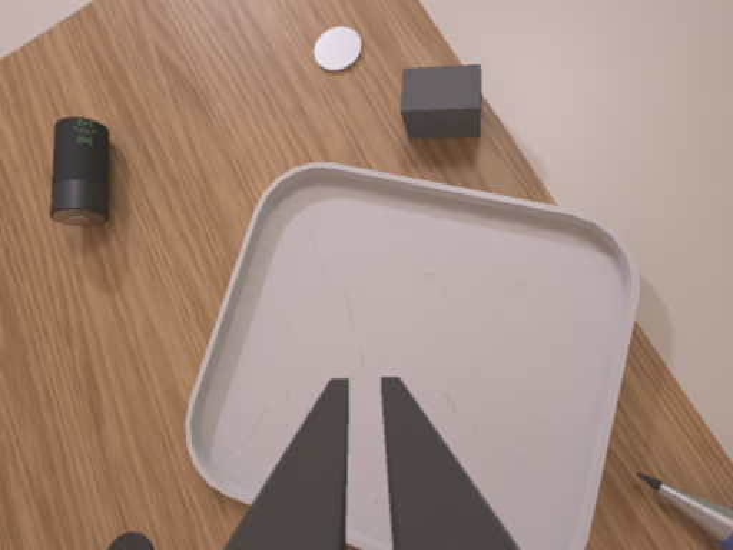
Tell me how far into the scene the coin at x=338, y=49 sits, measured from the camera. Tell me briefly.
About 277 millimeters from the camera.
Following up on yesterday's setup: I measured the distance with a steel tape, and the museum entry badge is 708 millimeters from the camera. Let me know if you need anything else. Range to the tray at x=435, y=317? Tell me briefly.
234 millimeters.
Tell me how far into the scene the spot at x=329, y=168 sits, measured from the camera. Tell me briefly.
The spot at x=329, y=168 sits about 252 millimeters away.
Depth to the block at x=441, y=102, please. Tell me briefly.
About 231 millimeters from the camera.
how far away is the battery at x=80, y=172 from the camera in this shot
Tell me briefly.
Depth: 269 millimeters.
